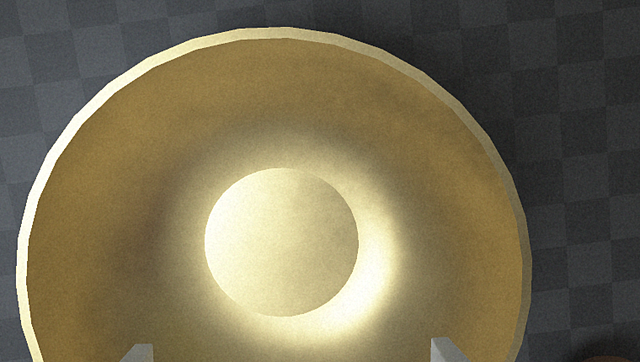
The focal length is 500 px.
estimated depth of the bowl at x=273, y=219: 20 cm
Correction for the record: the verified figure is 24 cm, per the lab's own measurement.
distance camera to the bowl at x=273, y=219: 24 cm
